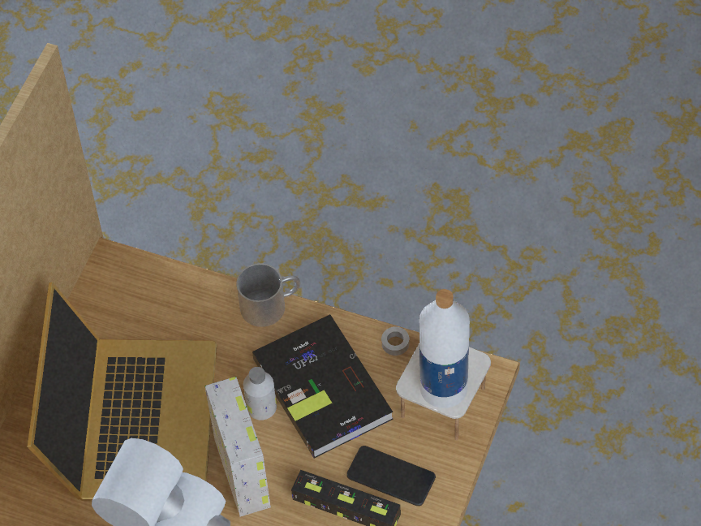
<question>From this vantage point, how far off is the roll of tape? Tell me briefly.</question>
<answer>3.98 meters.</answer>
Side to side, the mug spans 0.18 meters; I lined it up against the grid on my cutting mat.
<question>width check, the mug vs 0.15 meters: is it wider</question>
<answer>yes</answer>
